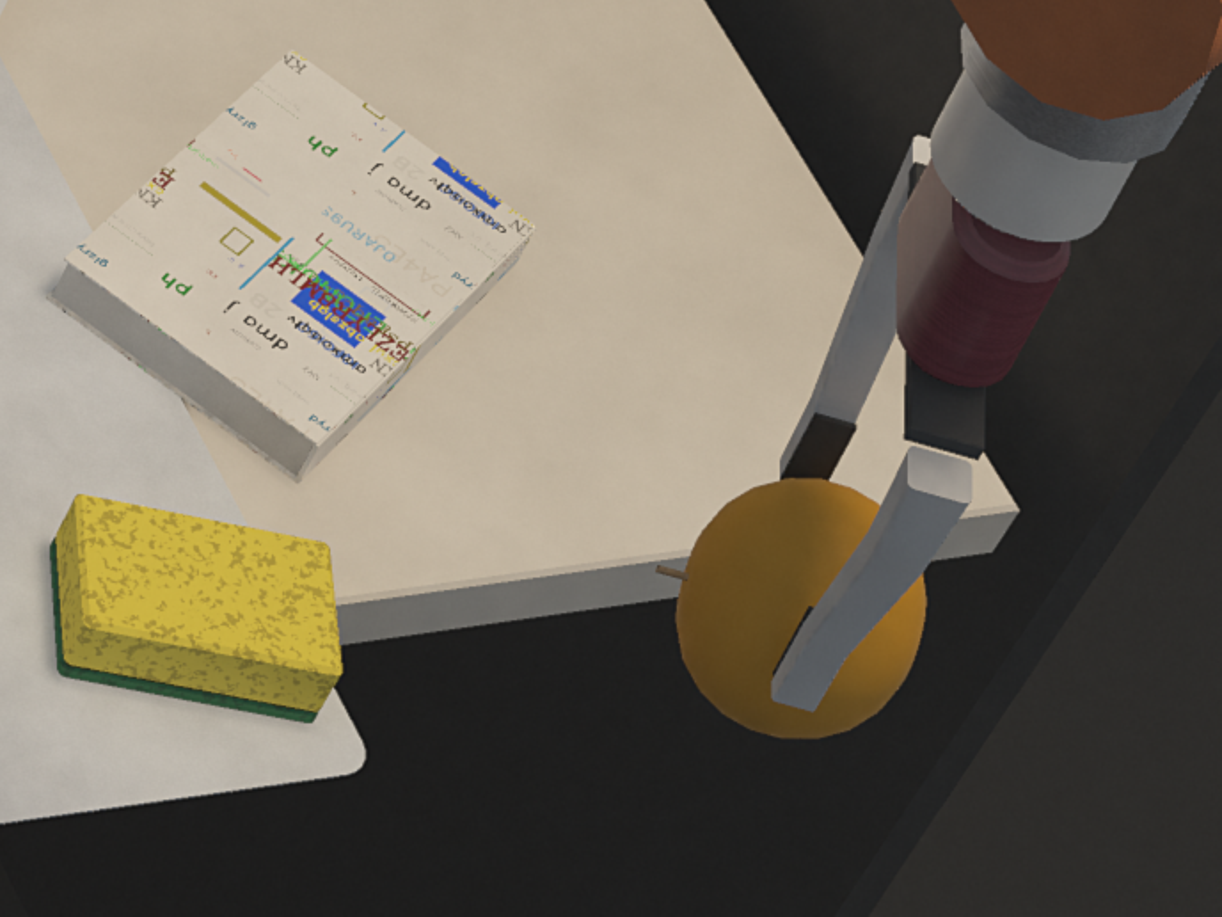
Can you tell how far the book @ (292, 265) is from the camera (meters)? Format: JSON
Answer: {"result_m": 2.76}
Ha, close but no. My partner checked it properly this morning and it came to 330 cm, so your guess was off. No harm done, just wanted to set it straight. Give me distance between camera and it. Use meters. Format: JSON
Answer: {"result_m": 3.3}
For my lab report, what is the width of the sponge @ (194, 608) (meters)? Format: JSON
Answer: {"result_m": 0.08}
